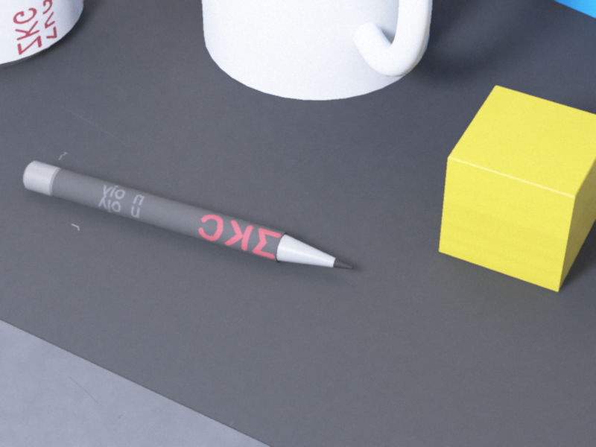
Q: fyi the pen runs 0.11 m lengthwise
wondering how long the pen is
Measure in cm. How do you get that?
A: Physical span ~ 11.0 cm (your figure)
So the length is 11.0 cm.
